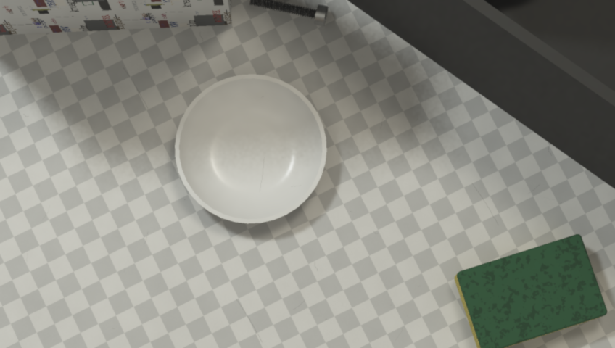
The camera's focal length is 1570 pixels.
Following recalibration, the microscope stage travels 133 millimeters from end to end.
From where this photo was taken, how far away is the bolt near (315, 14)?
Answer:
1124 millimeters.
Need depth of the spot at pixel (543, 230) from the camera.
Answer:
1113 millimeters.
